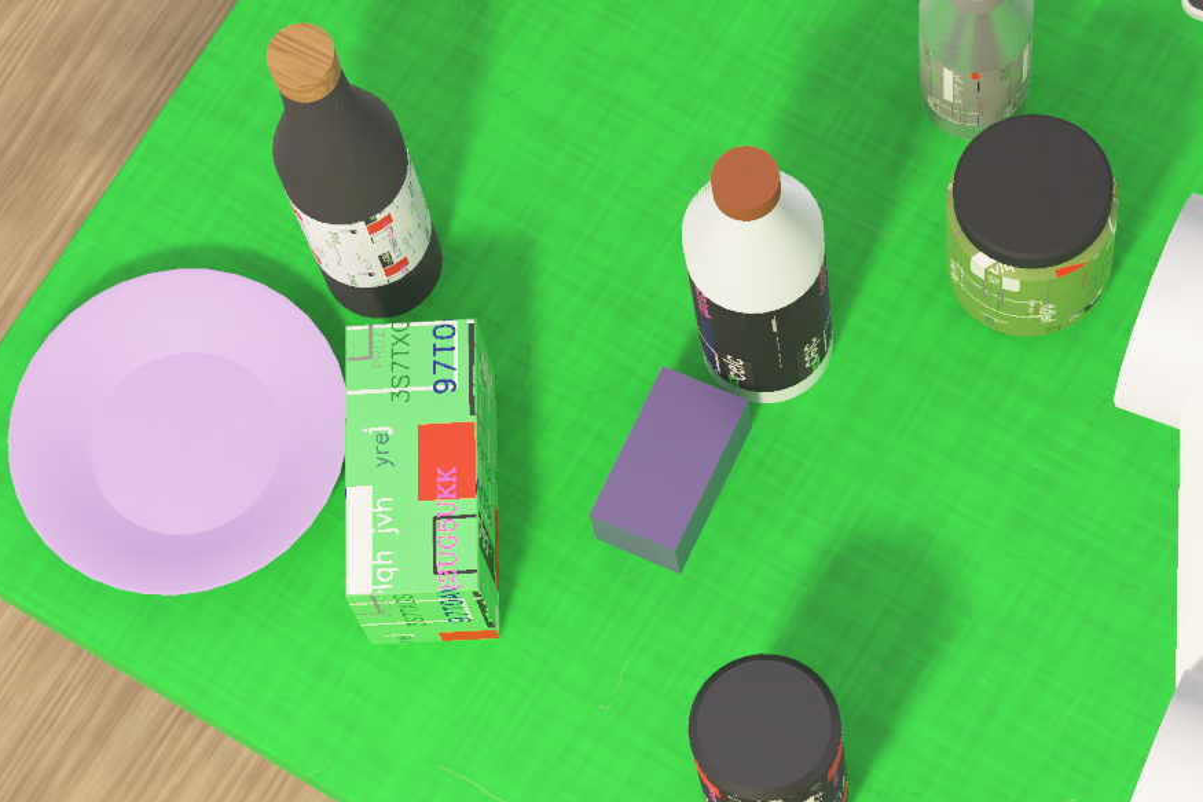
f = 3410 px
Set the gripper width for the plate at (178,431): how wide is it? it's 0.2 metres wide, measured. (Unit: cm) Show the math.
Real size = 20.0 cm (from the question)
No estimate is needed, so the answer is 20.0 cm.
